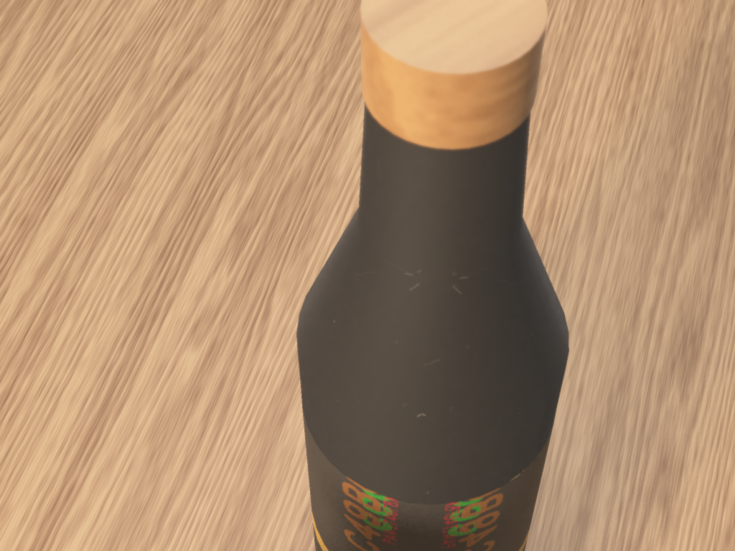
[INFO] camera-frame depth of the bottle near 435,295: 0.235 metres.
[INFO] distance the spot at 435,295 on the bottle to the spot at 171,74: 0.312 metres.
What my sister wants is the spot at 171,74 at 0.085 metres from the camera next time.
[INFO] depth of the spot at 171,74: 0.519 metres.
